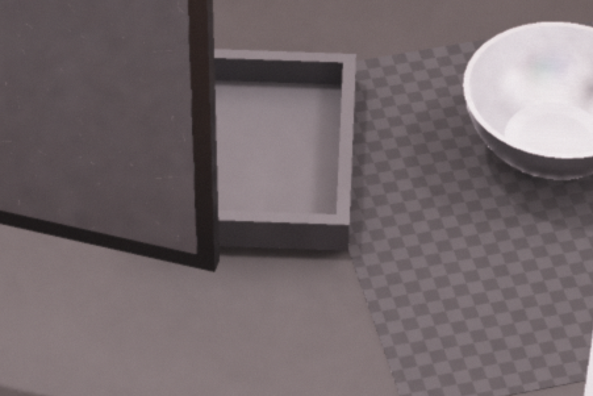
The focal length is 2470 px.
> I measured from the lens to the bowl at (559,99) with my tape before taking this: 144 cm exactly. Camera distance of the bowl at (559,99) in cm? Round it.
144 cm
